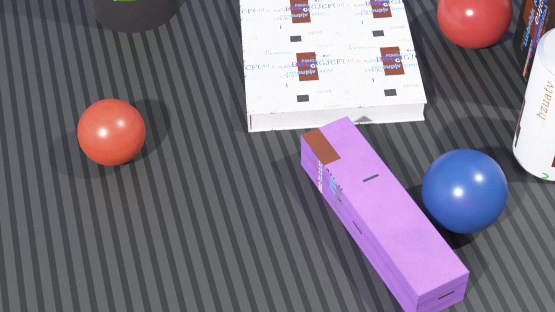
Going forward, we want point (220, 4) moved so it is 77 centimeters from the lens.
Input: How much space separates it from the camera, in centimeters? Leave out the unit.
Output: 94.6
